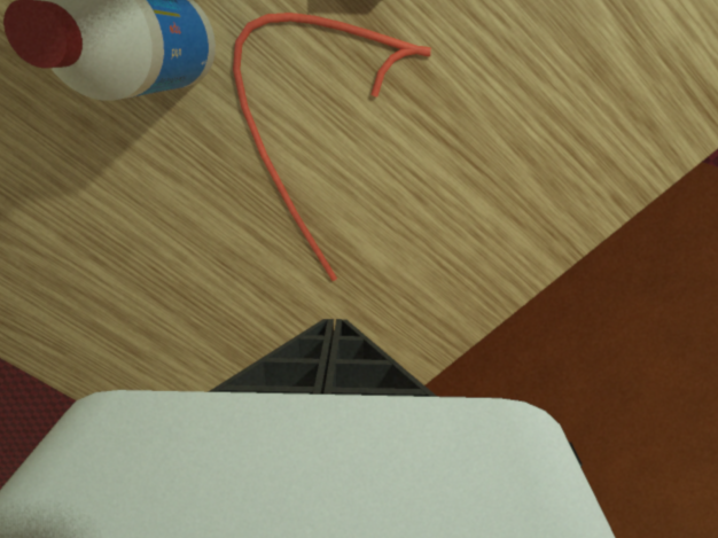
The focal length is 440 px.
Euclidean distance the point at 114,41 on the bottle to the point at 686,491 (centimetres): 57.8
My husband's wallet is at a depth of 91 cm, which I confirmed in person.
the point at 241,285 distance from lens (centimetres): 44.6
